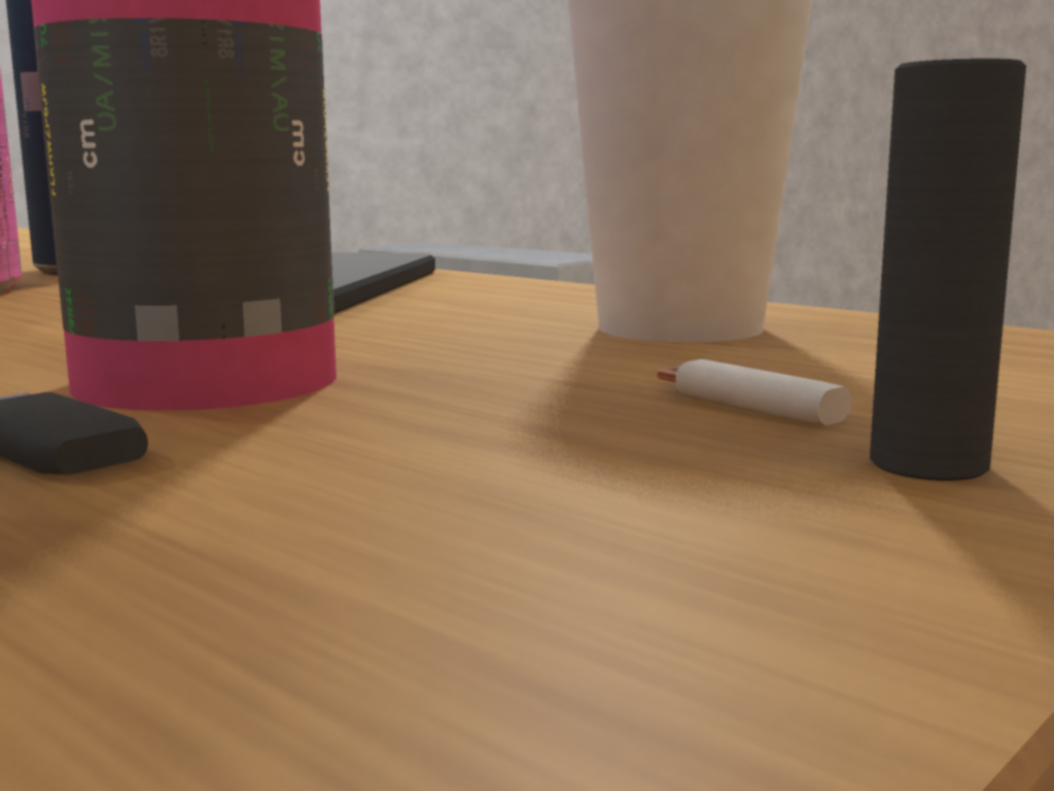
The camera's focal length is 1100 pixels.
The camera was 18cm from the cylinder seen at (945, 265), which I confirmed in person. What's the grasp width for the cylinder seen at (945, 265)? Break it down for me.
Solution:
Distance ≈ 18.0 cm (as stated)
Edges: (882, 263), (1006, 272)
Span in the image = √((1006 - 882)² + (272 - 263)²) = 124 px
Actual span = distance · span in the image / focal length = 18.0 · 124 / 1100 = 2.0 cm
